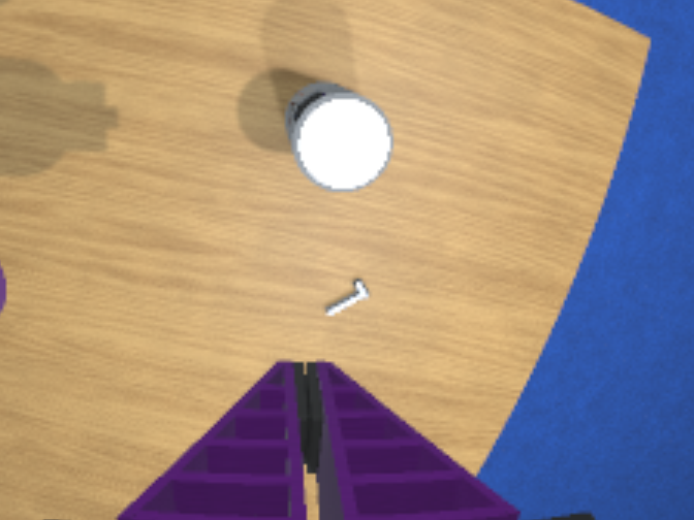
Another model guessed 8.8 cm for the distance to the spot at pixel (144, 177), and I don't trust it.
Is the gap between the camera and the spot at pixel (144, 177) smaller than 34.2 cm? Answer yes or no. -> No
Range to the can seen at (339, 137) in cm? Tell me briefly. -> 34.3 cm.
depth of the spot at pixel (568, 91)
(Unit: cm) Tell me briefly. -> Around 47.8 cm.
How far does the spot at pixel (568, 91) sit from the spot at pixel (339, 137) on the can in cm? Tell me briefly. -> ~26.9 cm
